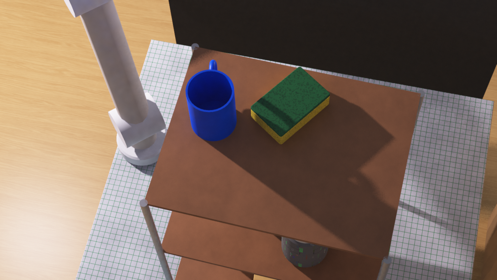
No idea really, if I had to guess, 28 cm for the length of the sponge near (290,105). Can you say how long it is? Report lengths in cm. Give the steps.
Depth ≈ 145.3 cm
Endpoints: (262, 128), (317, 81)
Span in pixels = sqrt((317 - 262)^2 + (128 - 81)^2) = 72 px
Focal length ≈ 930 px
Actual span = depth * span in pixels / focal length = 145.3 * 72 / 930 = 11.2 cm
